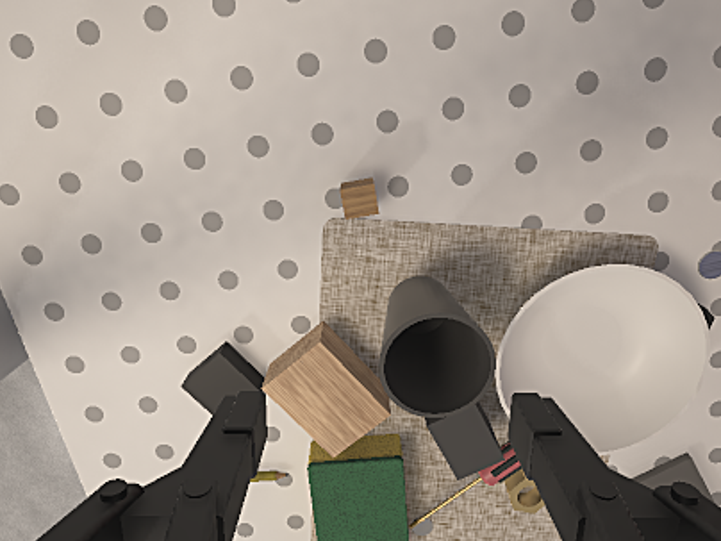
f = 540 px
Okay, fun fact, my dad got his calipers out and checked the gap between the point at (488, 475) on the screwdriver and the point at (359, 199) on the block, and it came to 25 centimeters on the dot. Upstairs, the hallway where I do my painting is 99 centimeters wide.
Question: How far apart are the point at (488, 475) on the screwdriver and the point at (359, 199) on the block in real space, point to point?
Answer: 25 centimeters

